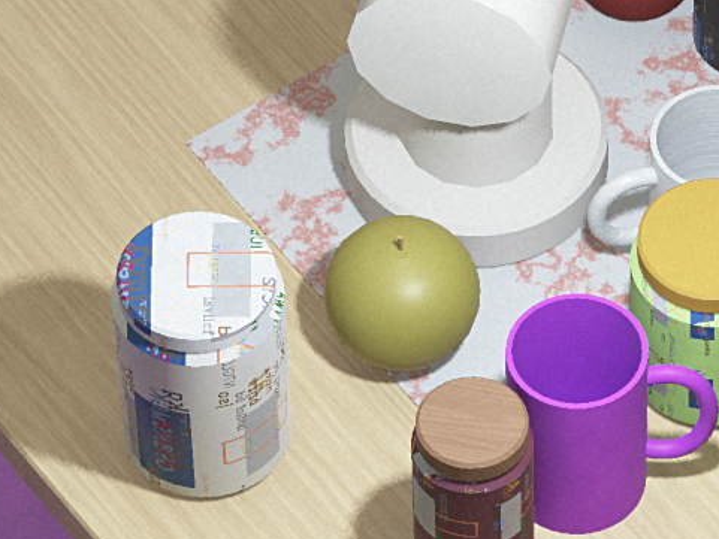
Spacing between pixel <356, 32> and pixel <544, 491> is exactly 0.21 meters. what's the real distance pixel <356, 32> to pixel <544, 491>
0.21 meters

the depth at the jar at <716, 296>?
approximately 2.92 meters

